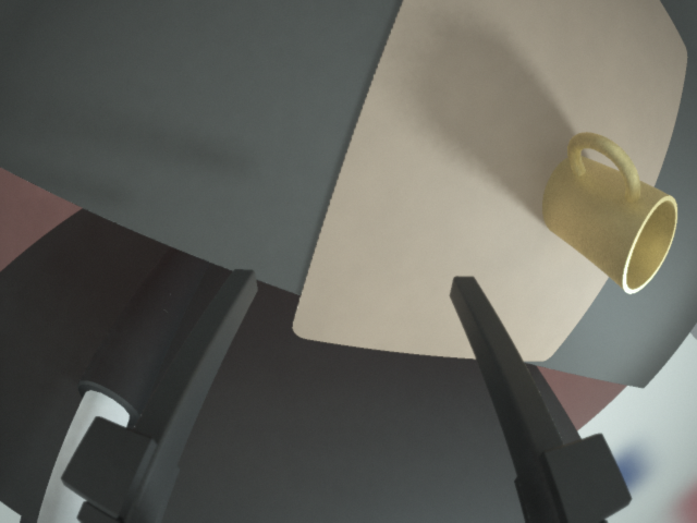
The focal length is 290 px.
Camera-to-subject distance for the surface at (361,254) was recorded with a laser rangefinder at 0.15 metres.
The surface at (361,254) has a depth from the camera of 0.15 metres.
